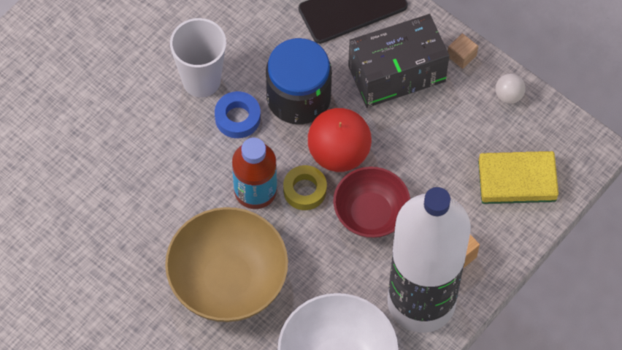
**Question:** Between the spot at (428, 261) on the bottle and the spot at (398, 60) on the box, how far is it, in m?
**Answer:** 0.39 m.

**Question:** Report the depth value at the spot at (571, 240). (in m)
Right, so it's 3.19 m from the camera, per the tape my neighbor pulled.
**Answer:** 3.19 m.

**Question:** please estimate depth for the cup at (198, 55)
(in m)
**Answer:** 2.6 m.

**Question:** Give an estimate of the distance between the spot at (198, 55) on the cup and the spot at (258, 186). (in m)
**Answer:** 0.24 m.

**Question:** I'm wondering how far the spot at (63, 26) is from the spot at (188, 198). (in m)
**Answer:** 0.32 m.

